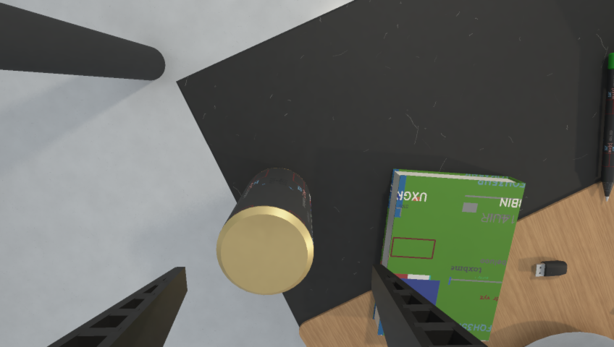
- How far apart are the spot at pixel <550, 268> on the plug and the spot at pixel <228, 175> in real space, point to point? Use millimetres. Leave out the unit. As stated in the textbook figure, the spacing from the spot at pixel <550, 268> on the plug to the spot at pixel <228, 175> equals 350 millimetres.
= 350
